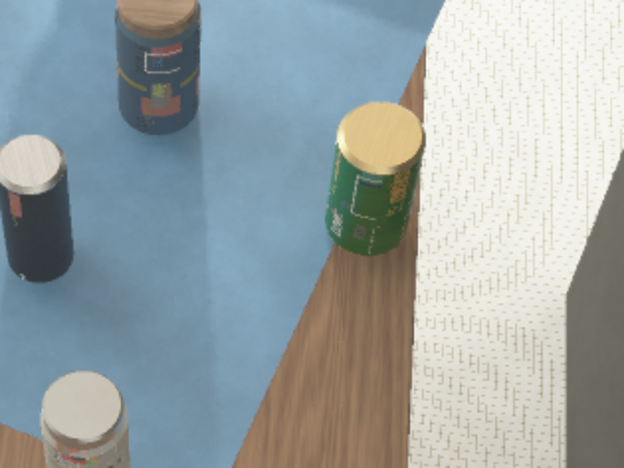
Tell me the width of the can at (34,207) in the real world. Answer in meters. 0.05
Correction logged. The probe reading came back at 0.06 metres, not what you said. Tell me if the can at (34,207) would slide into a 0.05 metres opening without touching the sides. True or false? False.
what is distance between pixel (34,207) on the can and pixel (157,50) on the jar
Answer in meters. 0.2
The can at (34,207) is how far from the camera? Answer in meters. 1.57
